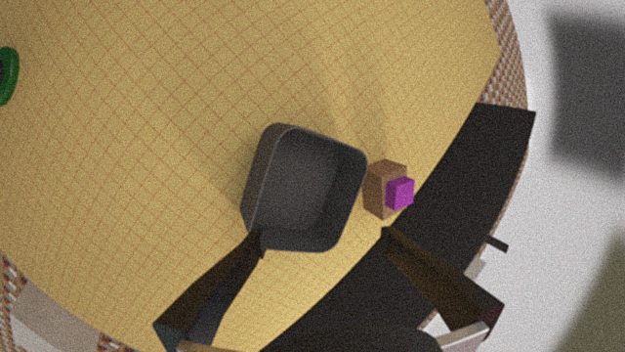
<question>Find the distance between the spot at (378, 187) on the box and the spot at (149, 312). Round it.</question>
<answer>~46 centimeters</answer>
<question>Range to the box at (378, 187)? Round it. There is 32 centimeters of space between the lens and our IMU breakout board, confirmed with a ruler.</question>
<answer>~34 centimeters</answer>
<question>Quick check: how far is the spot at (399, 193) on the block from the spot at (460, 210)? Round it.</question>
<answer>~46 centimeters</answer>
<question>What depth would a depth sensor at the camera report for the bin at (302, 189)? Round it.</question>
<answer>~33 centimeters</answer>
